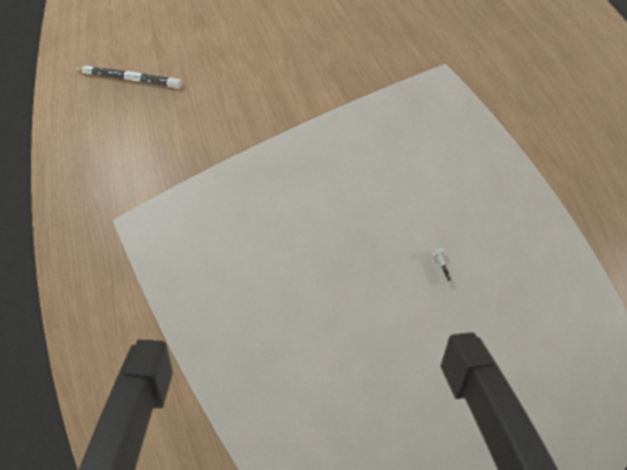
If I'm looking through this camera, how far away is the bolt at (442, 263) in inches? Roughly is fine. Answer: ~13 inches
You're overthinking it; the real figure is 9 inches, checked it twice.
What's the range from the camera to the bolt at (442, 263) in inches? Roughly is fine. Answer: 9 inches
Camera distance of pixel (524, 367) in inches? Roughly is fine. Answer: ~8 inches
